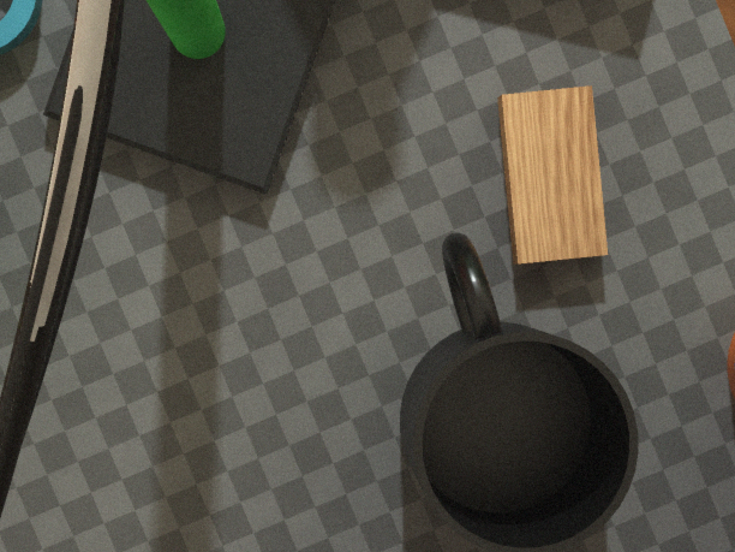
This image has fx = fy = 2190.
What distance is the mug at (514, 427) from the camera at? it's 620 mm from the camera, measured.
620 mm
